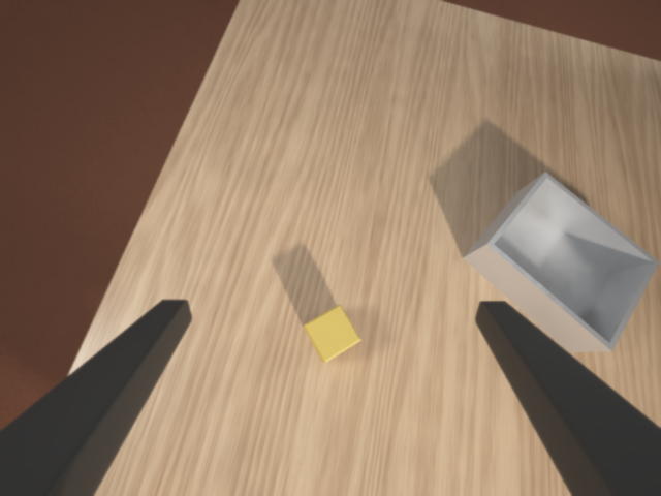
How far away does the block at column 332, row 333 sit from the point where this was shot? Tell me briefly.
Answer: Approximately 23.4 centimetres.
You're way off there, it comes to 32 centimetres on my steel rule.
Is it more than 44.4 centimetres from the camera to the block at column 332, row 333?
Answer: No
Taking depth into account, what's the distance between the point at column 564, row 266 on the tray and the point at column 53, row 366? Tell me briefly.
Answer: Straight line: 186.1 centimetres.
